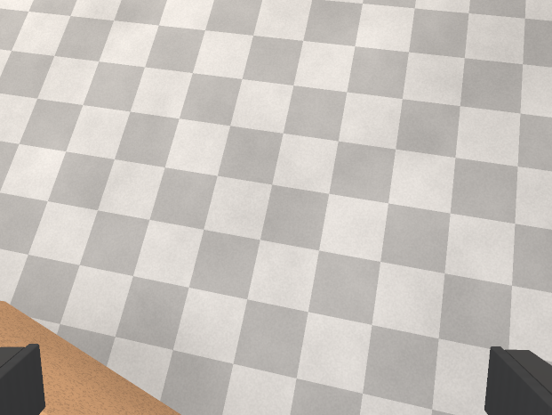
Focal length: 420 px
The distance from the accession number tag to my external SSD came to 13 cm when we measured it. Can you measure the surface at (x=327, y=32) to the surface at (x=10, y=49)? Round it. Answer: about 16 cm
